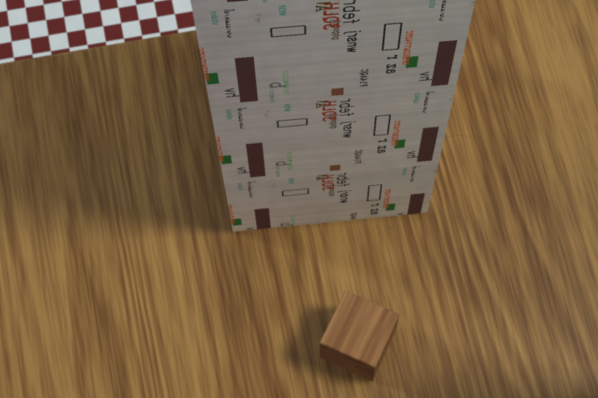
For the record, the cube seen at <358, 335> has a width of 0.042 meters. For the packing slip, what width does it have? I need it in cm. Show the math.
Actual span ≈ 4.2 cm, as given
There's nothing to calculate: the width is 4.2 cm.
